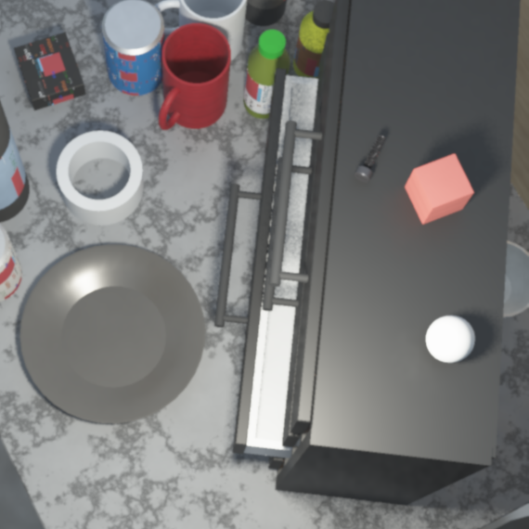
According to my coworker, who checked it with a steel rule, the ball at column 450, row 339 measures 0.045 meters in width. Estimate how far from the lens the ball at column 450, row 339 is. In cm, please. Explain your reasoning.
True size = 4.5 cm, as given
Endpoints: (427, 339), (473, 339)
Size in pixels = 473 - 427 = 46 px
Focal length ≈ 1050 px
Depth = focal length × true size / size in pixels = 1050 × 4.5 / 46 = 102.7 cm
